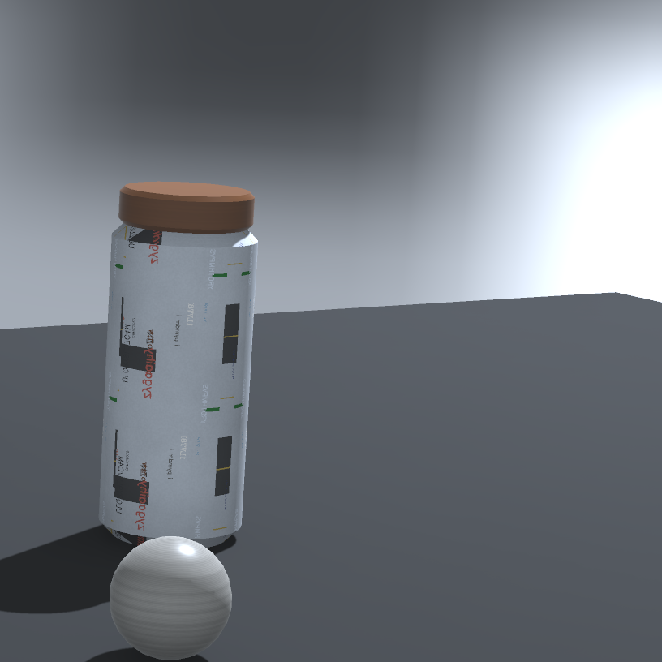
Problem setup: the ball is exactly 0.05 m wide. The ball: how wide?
0.05 m
